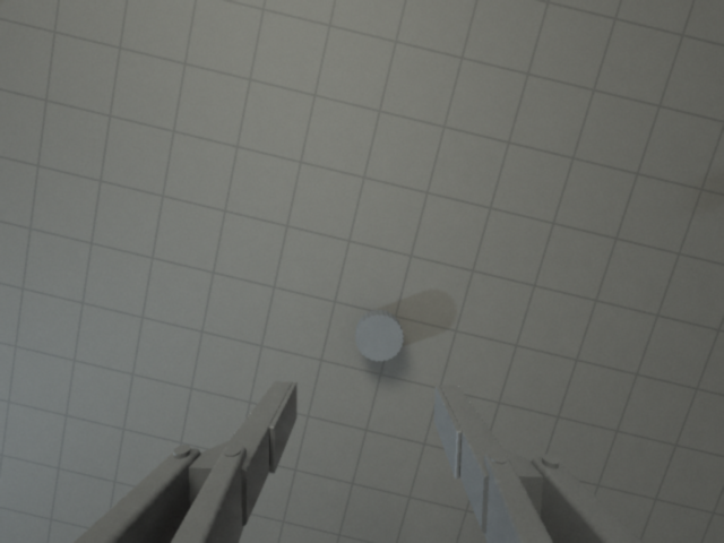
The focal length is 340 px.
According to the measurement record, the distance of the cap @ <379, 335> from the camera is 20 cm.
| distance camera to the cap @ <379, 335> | 20 cm. |
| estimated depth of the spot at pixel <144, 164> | 21 cm. |
